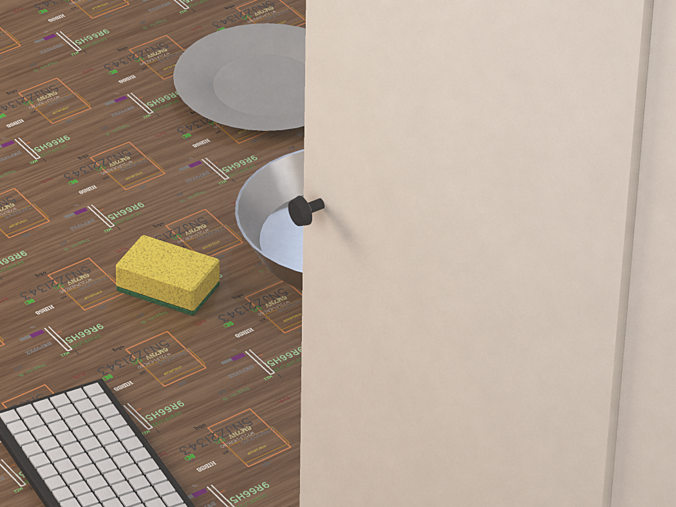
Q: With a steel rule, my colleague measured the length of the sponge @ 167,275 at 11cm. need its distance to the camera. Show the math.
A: Actual size = 11.0 cm, as given
Endpoints: (120, 259), (214, 290)
Apparent size = sqrt((214 - 120)^2 + (290 - 259)^2) = 99 px
Focal length ≈ 3530 px
Distance from the camera = focal length * actual size / apparent size = 3530 * 11.0 / 99 = 392.2 cm
